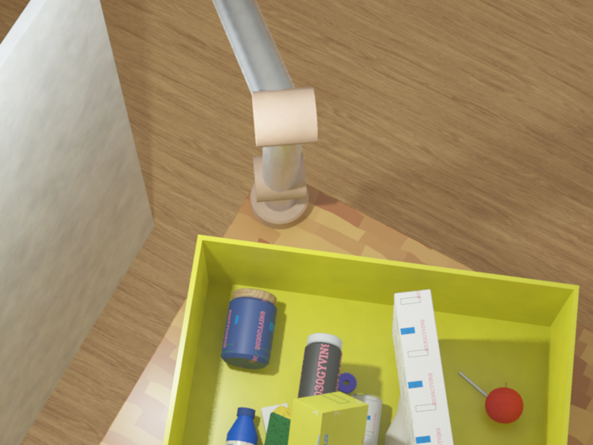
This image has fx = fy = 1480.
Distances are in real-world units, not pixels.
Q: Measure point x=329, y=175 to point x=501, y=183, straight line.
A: 0.4 meters.
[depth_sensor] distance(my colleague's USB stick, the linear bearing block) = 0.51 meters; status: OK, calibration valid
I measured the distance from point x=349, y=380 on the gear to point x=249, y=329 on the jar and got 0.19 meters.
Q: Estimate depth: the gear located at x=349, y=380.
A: 2.42 meters.
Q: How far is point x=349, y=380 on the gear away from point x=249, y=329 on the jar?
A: 0.19 meters.
